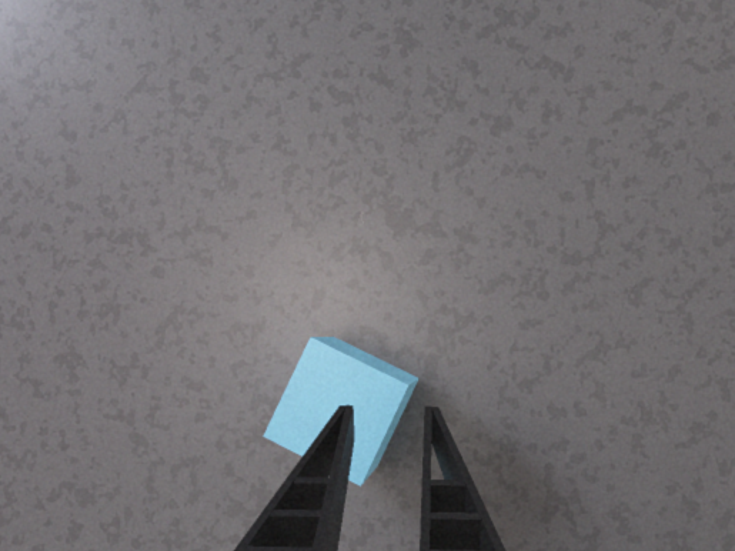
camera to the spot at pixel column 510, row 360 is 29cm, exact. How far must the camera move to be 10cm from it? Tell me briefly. That would be 19cm.
